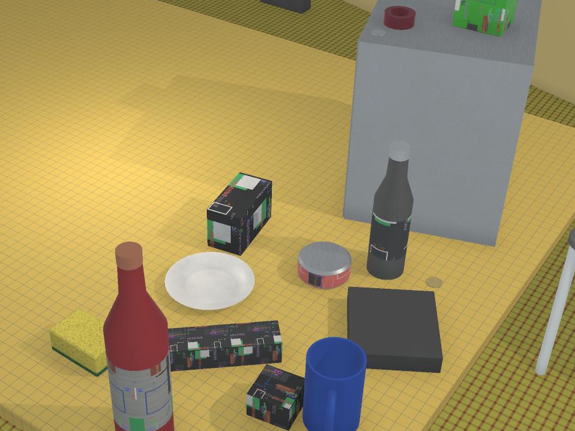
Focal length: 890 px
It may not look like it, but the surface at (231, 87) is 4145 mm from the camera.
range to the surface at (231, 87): 4145 mm.
